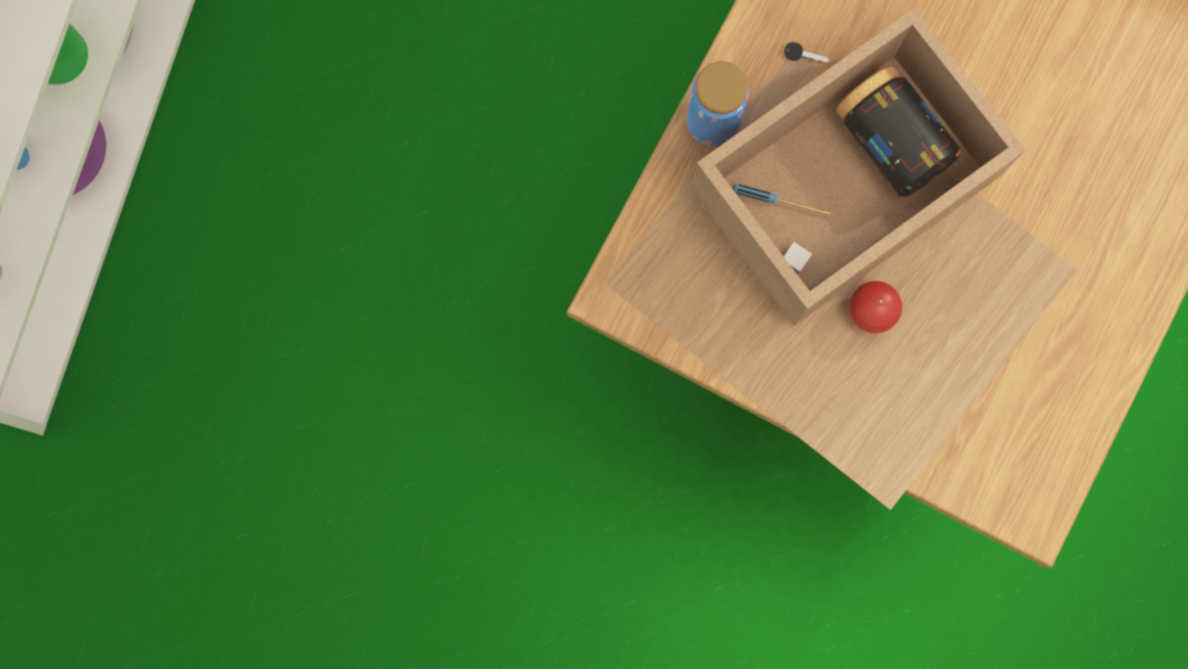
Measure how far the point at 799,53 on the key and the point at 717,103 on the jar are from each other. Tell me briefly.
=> About 0.2m, straight-line.
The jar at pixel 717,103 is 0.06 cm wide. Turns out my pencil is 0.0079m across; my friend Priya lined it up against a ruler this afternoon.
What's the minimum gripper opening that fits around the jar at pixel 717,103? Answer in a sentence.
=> About 0.06m, going by the photo. Is 0.06 cm a typo?
